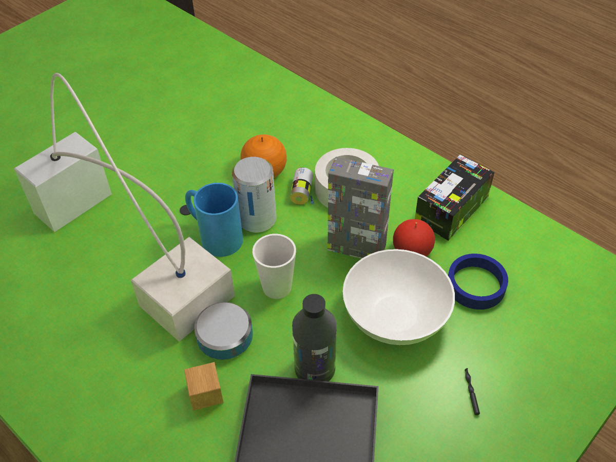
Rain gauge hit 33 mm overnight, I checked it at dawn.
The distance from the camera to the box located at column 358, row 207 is 1122 mm.
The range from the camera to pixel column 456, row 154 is 2325 mm.
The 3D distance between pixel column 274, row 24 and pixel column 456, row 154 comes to 932 mm.
